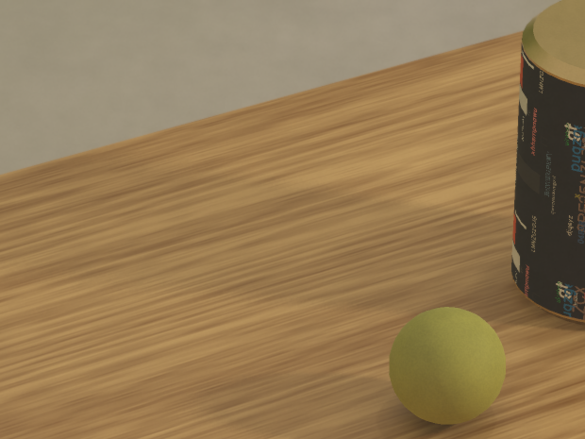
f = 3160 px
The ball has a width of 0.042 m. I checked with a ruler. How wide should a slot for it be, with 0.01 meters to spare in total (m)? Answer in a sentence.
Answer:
That comes to 0.052 meters.
